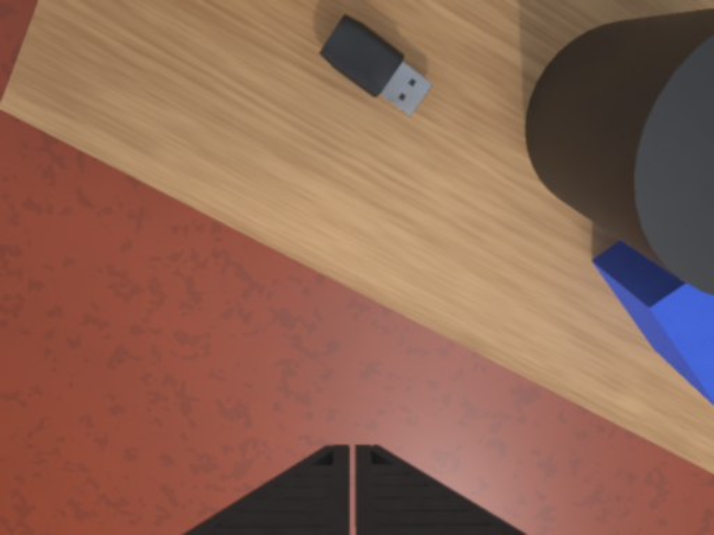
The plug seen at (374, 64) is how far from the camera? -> Looks like 189 millimetres.
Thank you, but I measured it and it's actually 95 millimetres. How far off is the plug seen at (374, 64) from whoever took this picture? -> 95 millimetres, as you mentioned.
